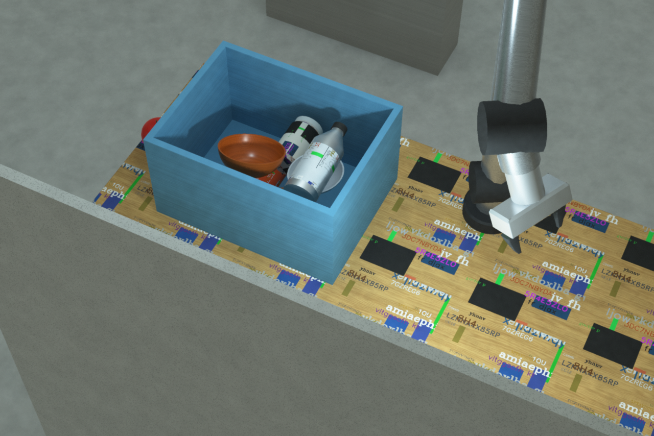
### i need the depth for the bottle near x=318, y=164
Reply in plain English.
The depth at the bottle near x=318, y=164 is 2.13 m.

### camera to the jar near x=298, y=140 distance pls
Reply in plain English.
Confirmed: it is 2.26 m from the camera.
Seen from the camera, the jar near x=298, y=140 lies at a depth of 2.26 m.

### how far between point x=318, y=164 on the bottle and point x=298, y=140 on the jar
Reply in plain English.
A straight line from point x=318, y=164 on the bottle to point x=298, y=140 on the jar would be 0.14 m long.

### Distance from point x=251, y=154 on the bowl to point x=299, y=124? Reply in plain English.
Straight-line distance, point x=251, y=154 on the bowl to point x=299, y=124: 0.11 m.

